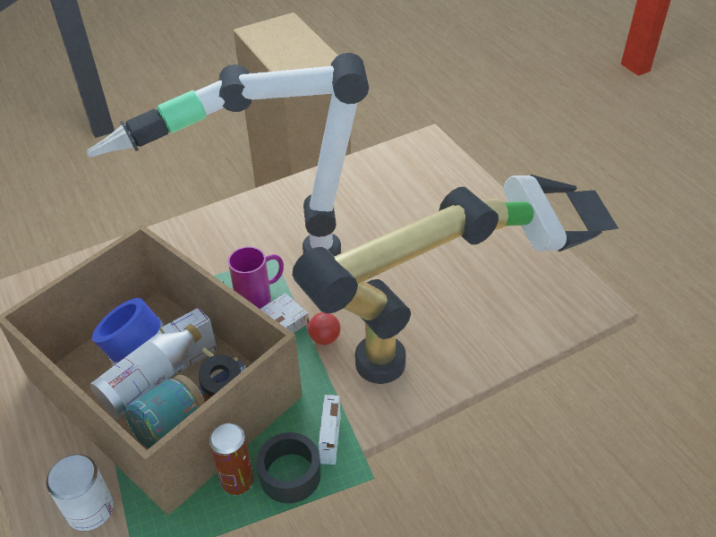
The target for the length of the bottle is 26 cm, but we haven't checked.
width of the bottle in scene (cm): 6
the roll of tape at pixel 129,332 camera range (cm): 128
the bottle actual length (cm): 19
